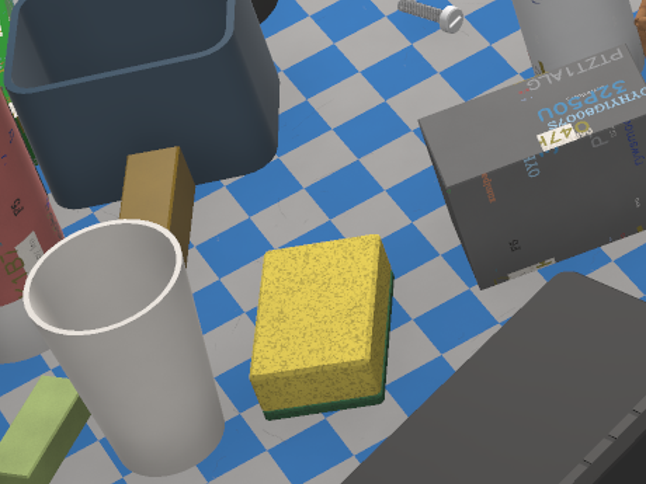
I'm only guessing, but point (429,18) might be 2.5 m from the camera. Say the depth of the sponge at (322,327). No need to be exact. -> 1.8 m
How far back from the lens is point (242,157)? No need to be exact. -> 2 m
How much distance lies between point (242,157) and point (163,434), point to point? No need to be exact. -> 0.2 m
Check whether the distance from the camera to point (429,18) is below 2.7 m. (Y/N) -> Y
